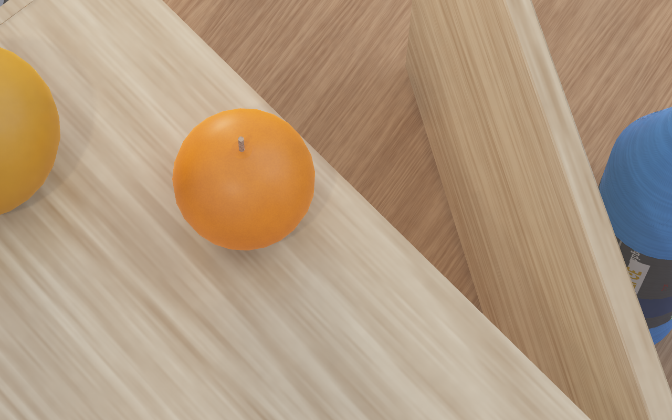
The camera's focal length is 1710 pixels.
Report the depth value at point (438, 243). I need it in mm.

1127 millimeters.

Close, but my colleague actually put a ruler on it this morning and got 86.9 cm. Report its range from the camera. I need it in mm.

869 millimeters.

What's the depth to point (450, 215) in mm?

876 millimeters.

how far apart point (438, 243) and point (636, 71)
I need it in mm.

149 millimeters.

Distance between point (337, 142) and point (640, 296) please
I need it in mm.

193 millimeters.

